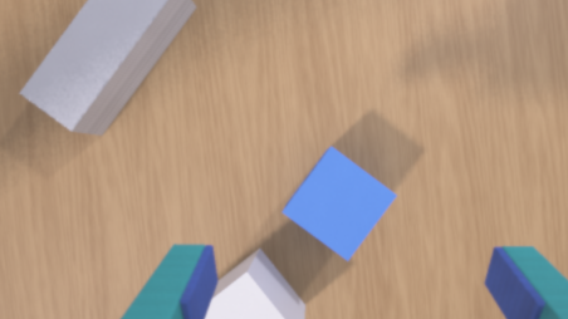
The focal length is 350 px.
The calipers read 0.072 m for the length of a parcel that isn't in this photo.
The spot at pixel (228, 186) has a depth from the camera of 0.237 m.
